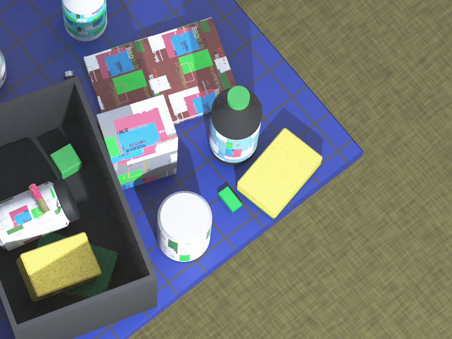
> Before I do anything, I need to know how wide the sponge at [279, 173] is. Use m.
The width across the sponge at [279, 173] works out to 0.07 metres.
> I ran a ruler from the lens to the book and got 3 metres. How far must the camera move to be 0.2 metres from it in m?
Going by the figure you gave, it's 2.8 metres.
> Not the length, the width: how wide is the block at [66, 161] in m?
Edge to edge, the block at [66, 161] spans 0.04 metres.
